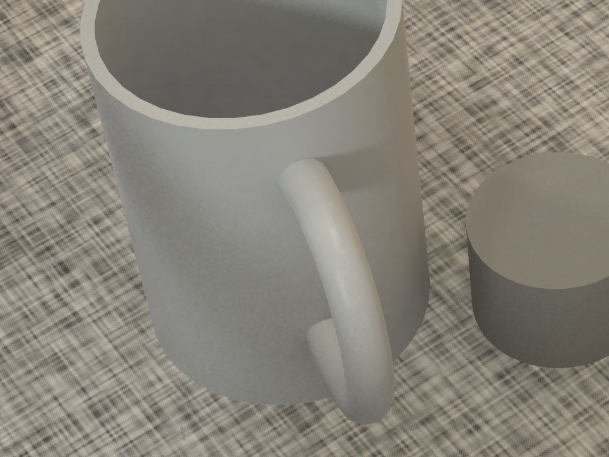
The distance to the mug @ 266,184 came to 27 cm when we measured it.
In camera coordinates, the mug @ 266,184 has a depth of 27 cm.
